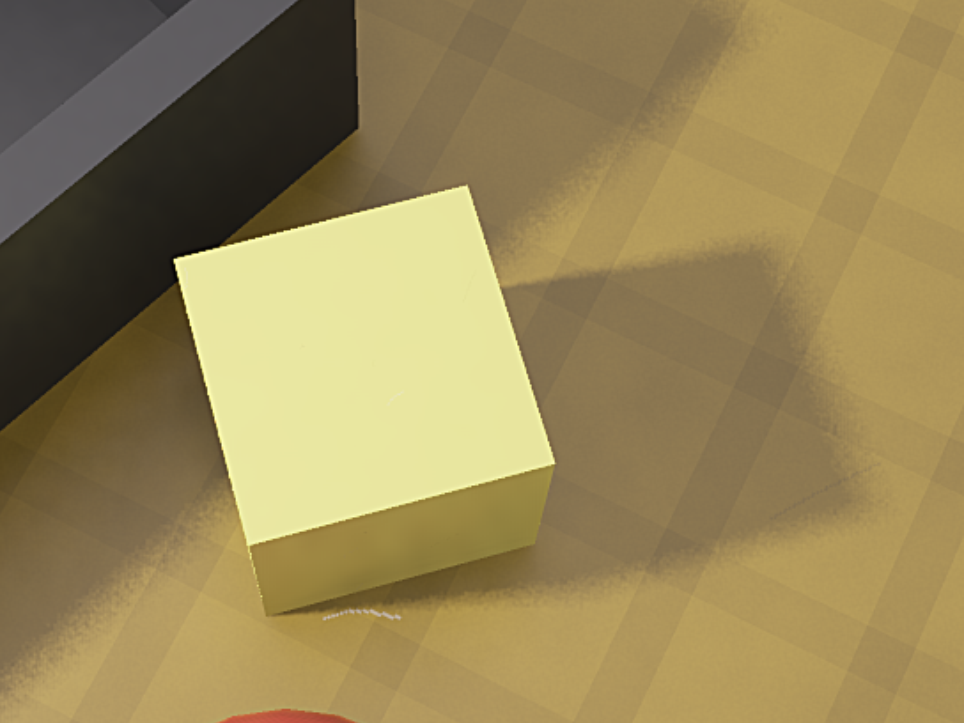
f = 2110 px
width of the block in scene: 6 cm
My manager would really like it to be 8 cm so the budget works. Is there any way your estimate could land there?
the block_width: 6 cm
